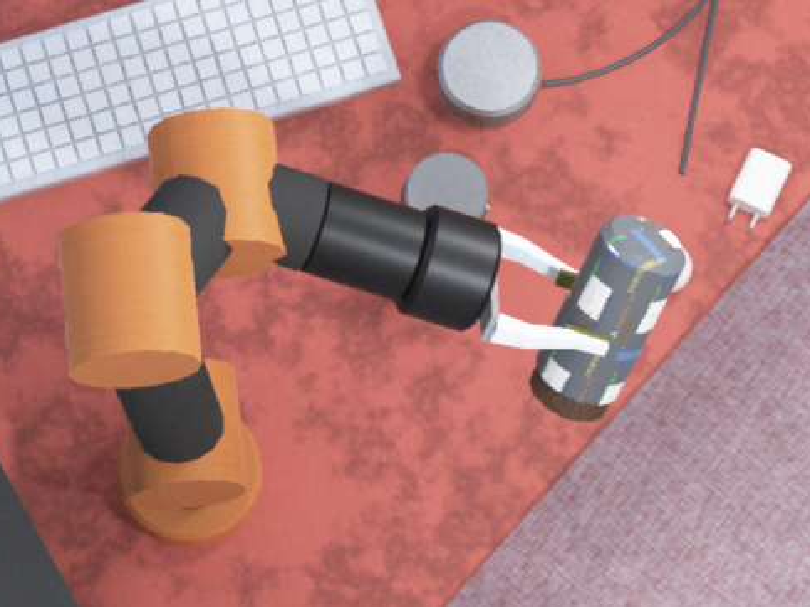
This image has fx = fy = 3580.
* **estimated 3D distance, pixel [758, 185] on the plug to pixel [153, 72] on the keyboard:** 0.51 m
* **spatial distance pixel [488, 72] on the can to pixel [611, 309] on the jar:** 0.48 m
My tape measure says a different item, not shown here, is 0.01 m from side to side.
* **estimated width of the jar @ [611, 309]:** 0.06 m
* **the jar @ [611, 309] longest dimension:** 0.15 m
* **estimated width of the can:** 0.08 m
